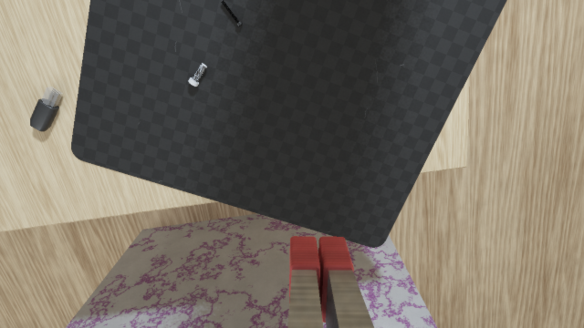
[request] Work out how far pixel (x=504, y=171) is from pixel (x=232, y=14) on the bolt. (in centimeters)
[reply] About 100.1 centimeters
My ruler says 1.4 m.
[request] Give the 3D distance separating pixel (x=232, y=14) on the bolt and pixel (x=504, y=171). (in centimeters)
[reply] 140 centimeters
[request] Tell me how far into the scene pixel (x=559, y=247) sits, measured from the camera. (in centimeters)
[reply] About 154.1 centimeters
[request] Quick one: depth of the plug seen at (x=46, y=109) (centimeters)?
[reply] About 44.7 centimeters
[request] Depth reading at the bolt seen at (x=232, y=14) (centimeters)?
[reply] About 41.9 centimeters
